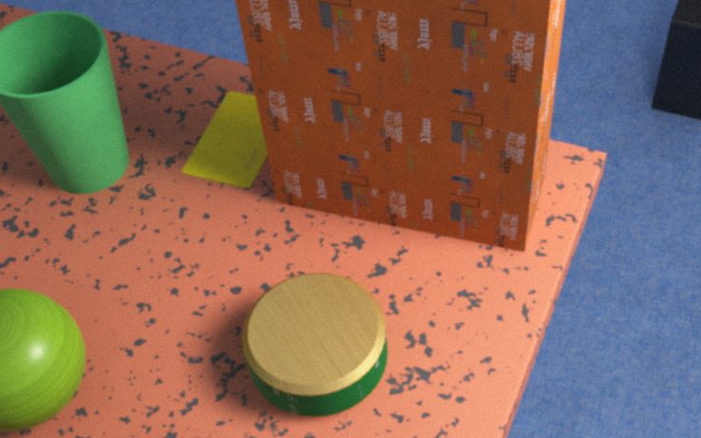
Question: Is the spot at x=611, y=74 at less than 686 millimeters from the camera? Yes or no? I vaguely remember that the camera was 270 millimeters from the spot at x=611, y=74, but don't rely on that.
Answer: no

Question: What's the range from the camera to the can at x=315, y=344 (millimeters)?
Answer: 577 millimeters

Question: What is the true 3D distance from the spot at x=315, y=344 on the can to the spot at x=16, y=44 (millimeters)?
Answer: 293 millimeters

